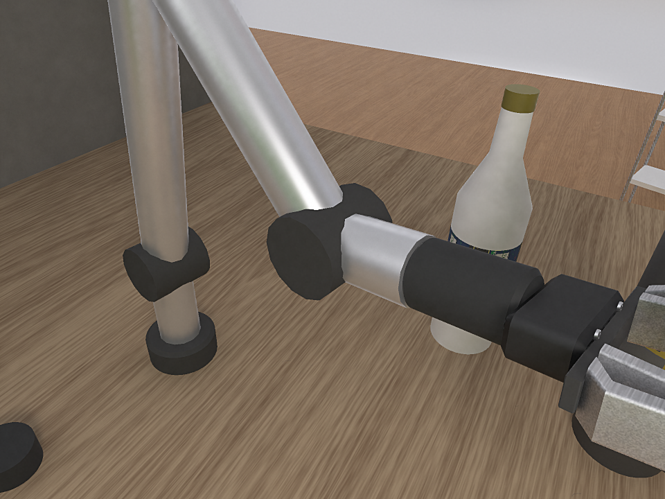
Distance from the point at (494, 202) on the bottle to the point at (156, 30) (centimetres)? Approx. 32.7 centimetres.
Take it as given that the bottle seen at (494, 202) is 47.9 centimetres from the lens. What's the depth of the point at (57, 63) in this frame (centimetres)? Approx. 89.4 centimetres.
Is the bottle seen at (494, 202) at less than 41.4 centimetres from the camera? Nope.
